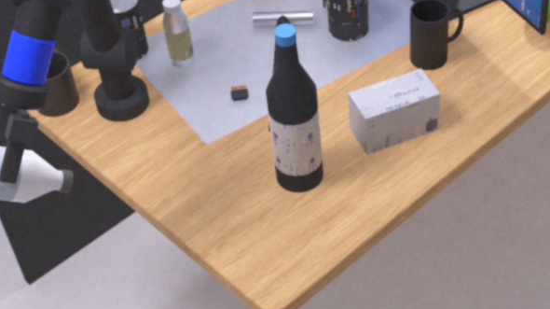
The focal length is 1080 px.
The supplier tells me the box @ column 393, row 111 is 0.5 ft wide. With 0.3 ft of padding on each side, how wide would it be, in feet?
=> That would be 1.1 ft.
